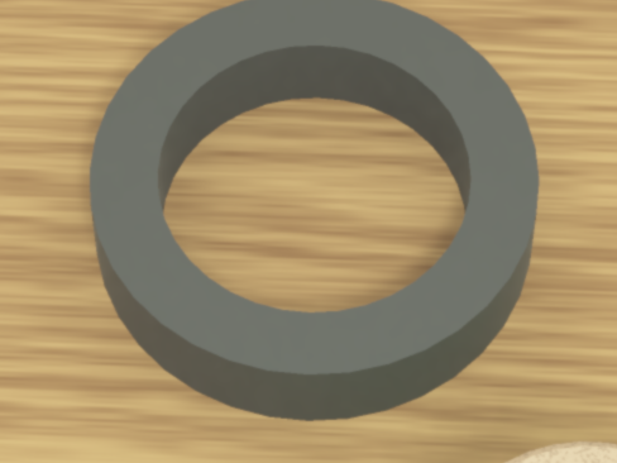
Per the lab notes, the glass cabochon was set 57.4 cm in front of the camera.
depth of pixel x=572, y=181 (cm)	73.2
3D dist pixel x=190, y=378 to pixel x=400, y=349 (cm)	5.3
